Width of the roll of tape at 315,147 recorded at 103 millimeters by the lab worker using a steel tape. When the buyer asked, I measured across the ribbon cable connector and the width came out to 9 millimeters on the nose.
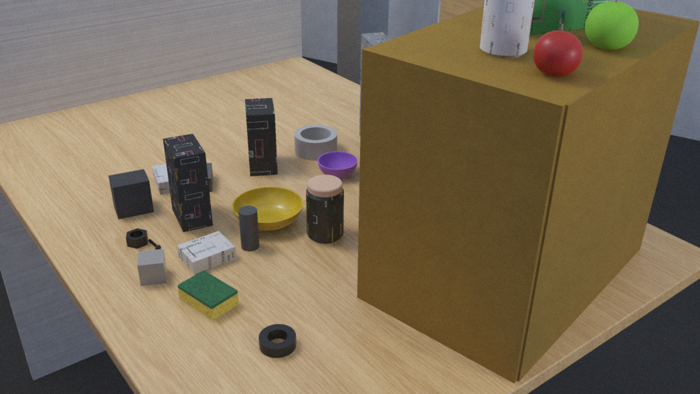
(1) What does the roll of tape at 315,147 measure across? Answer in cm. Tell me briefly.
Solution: 10.3cm wide.
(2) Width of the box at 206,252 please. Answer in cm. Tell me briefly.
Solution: 9.7cm
